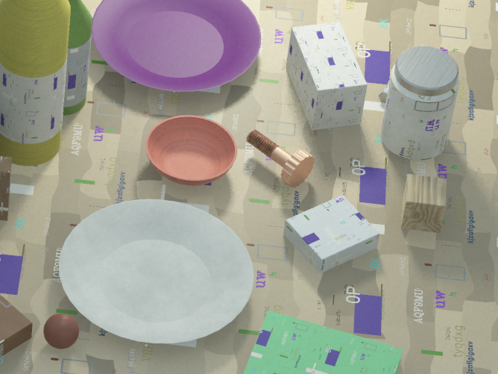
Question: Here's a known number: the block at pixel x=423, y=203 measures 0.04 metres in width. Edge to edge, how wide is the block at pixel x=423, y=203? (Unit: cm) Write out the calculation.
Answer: Physical span ≈ 4.0 cm (given)
So the width is 4.0 cm.
